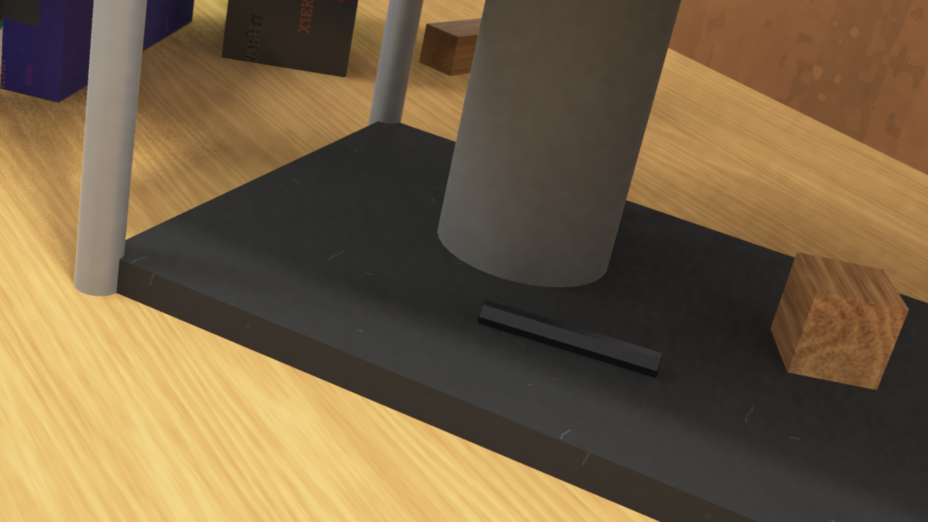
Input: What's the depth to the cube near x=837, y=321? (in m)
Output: 0.43 m
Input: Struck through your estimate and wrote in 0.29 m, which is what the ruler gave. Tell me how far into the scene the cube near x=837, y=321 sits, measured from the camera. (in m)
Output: 0.29 m
